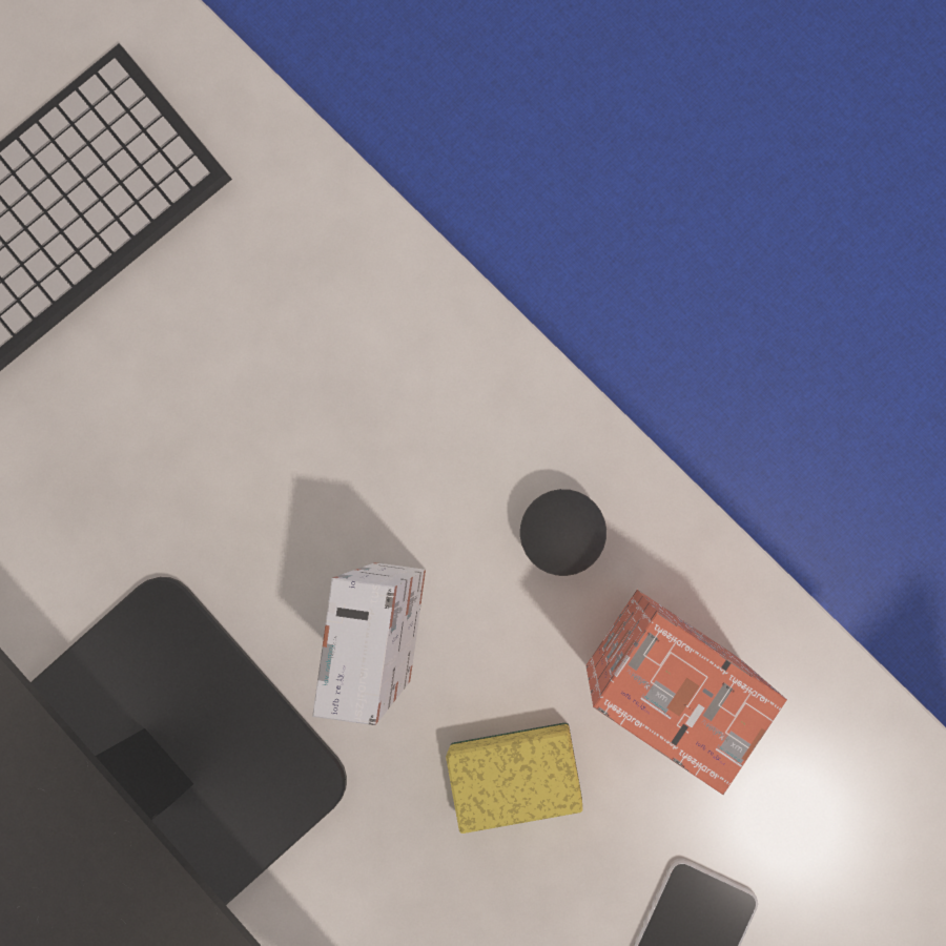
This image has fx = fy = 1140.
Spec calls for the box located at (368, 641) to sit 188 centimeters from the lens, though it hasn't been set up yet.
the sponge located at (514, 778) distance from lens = 81 centimeters.
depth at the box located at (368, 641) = 68 centimeters.
